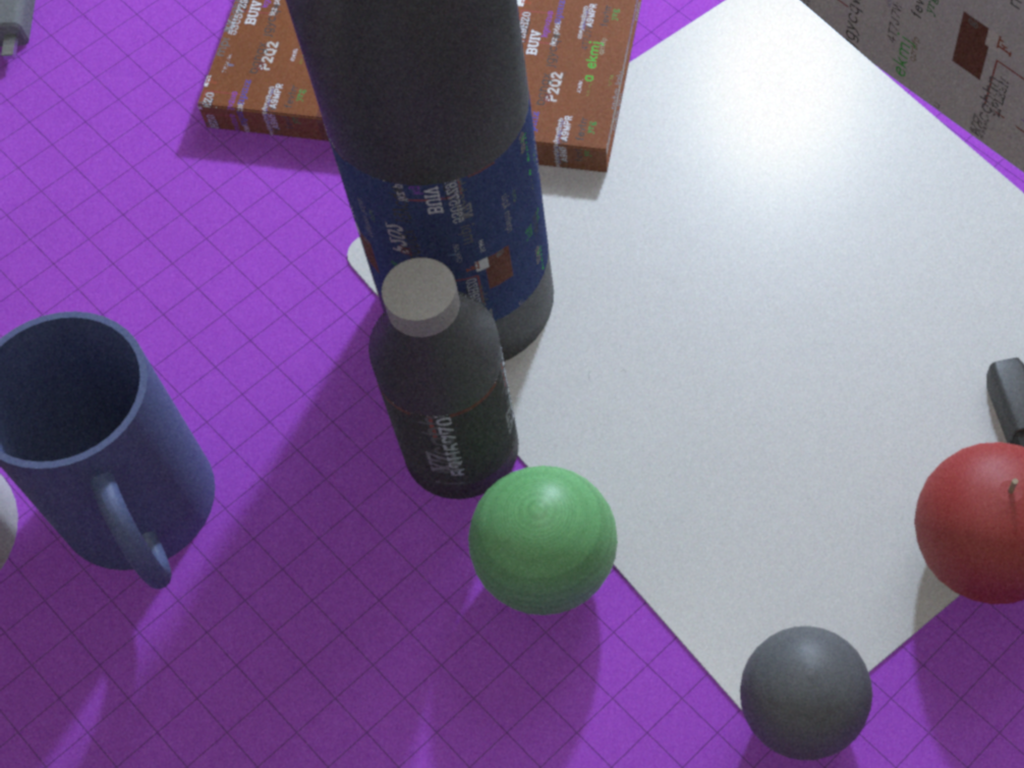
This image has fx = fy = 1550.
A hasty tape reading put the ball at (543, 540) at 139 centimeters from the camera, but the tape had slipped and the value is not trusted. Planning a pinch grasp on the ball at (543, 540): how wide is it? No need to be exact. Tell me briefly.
In reality, the ball at (543, 540) is 6 centimeters wide.
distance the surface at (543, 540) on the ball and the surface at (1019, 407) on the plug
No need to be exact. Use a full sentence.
The vector from the surface at (543, 540) on the ball to the surface at (1019, 407) on the plug has a length of 24 centimeters.
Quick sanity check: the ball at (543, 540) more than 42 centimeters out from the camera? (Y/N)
Y
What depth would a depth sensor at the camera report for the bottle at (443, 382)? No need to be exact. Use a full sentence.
In camera coordinates, the bottle at (443, 382) has a depth of 65 centimeters.
